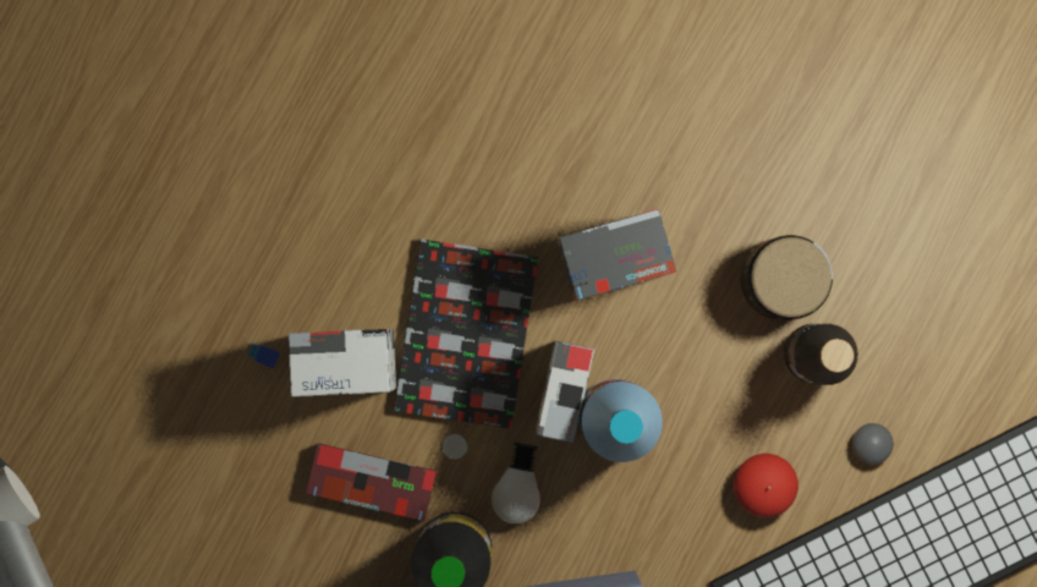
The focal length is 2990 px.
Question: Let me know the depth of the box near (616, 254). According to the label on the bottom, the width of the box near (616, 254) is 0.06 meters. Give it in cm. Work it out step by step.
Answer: True span ≈ 6.0 cm (given)
Edge pixels: (607, 224), (625, 287)
Apparent span = sqrt((625 - 607)^2 + (287 - 224)^2) = 66 px
Distance from the camera = focal length * true span / apparent span = 2990 * 6.0 / 66 = 271.8 cm
